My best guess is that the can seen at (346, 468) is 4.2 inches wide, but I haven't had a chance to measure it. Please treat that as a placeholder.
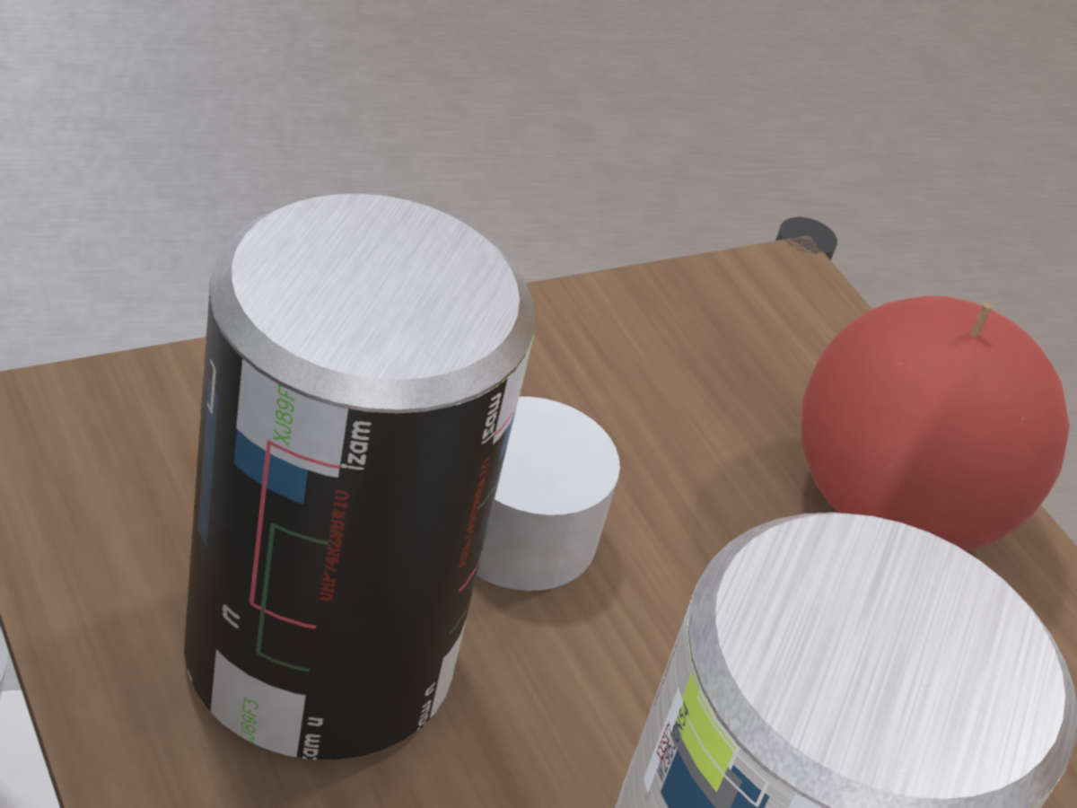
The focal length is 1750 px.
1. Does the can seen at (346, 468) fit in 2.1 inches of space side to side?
No.
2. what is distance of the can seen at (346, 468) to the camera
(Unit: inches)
13.4
